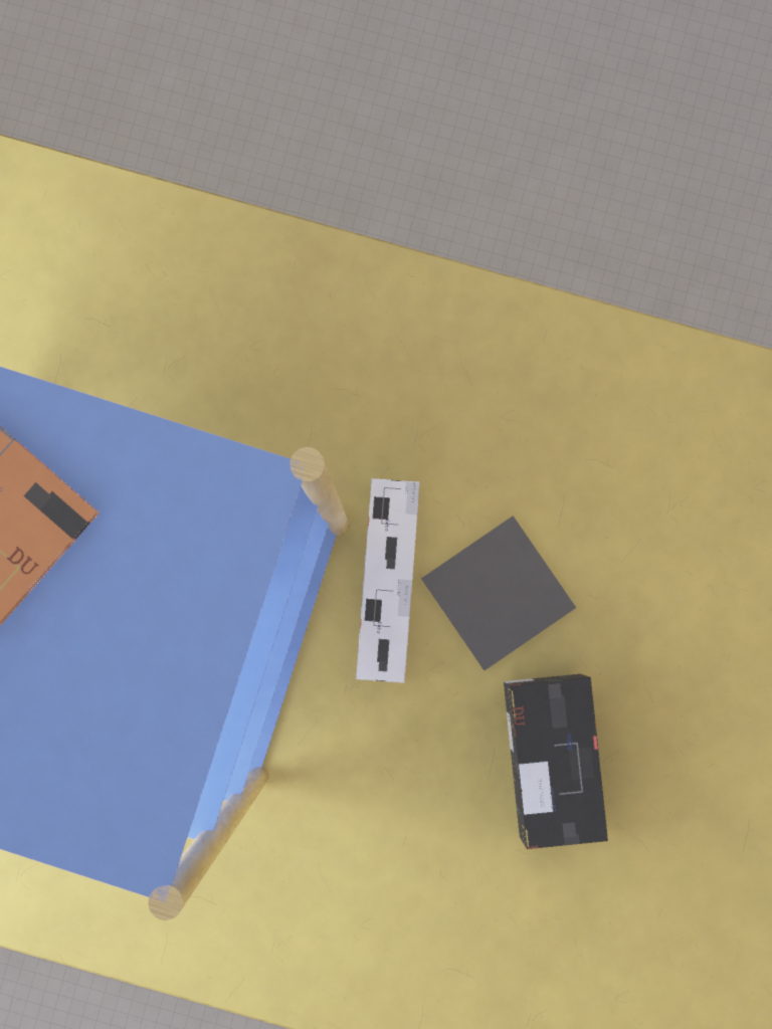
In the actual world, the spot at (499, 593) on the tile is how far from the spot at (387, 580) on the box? 11 centimeters
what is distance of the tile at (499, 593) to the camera 163 centimeters
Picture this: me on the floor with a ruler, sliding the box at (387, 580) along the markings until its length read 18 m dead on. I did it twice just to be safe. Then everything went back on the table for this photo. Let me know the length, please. Roughly 18 centimeters. The 18 m figure must have the wrong number or unit.
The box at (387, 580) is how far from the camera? 160 centimeters
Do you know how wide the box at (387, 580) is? 4 centimeters
